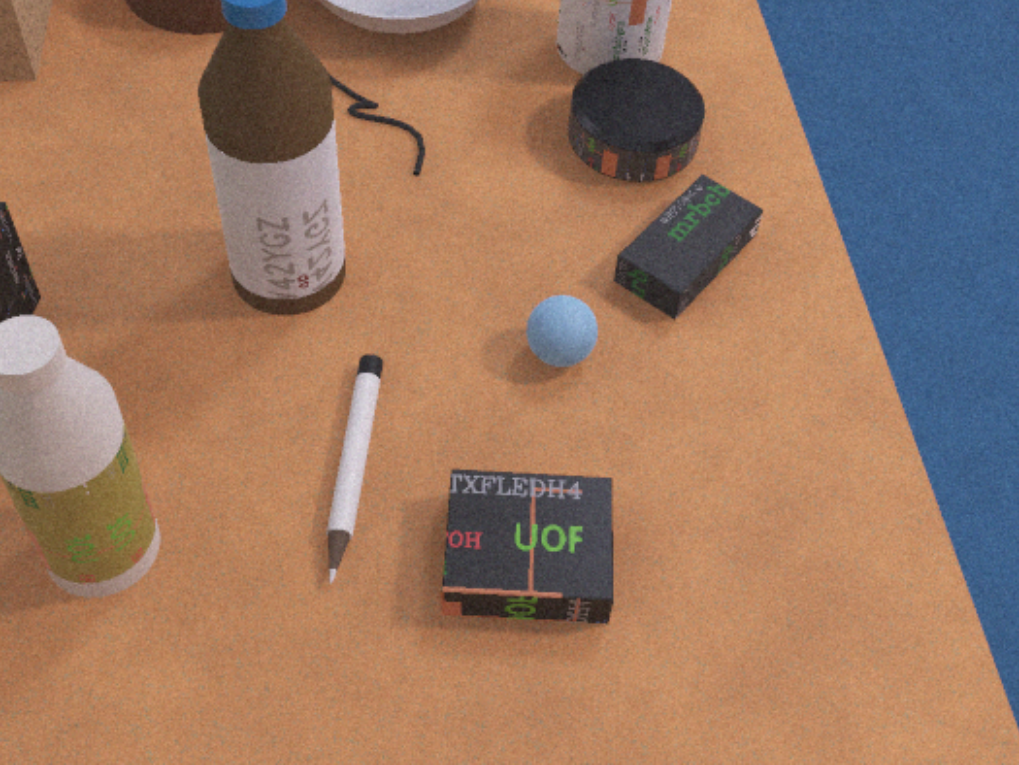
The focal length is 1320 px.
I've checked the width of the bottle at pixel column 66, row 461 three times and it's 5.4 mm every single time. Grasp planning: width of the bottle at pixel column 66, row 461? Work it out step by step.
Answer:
5.4 mm can't be right, so I'll go by the picture.
Depth ≈ 56.8 cm
Opposite edges: (3, 481), (124, 429)
Span in the image = √((124 − 3)² + (481 − 429)²) = 132 px
Actual span = depth × span in the image ÷ focal length = 56.8 × 132 ÷ 1320 = 5.7 cm
